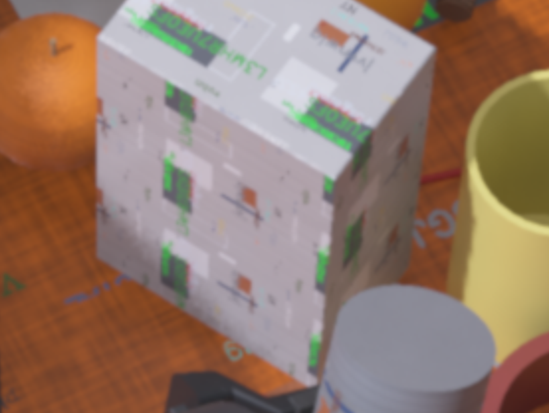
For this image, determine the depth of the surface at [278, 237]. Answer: 5.5 ft
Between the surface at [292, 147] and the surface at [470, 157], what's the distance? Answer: 0.3 ft
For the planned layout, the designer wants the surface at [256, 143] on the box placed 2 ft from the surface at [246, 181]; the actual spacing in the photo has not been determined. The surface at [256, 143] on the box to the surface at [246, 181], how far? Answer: 0.1 ft
